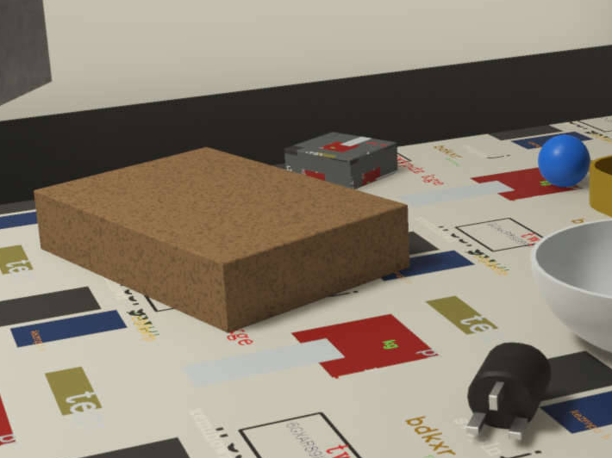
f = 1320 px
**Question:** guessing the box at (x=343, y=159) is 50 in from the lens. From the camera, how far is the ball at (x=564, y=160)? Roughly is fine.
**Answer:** Around 42 in

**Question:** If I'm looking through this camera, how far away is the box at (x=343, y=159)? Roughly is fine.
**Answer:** Around 43 in

